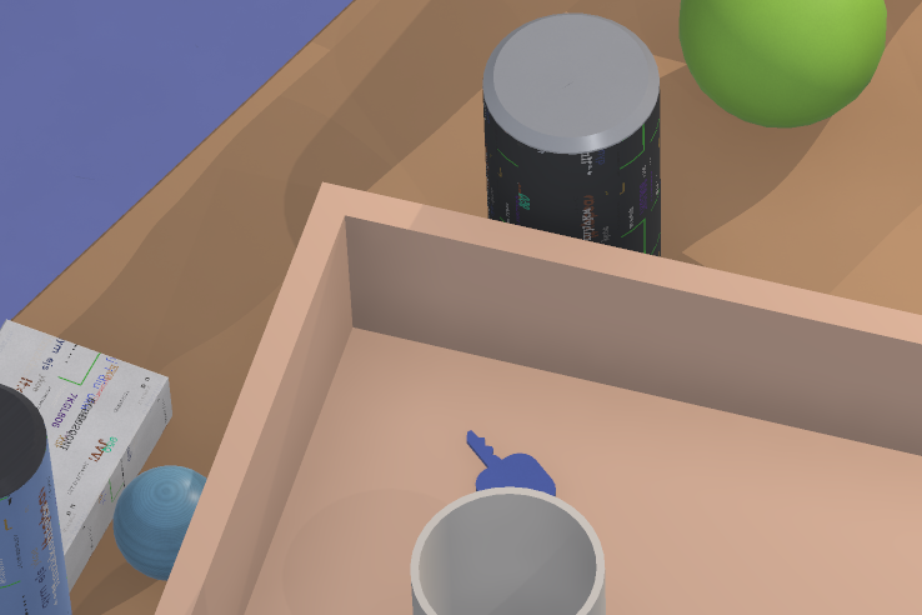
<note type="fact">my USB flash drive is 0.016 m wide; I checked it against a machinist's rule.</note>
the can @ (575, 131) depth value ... 2.4 m
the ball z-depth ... 2.39 m
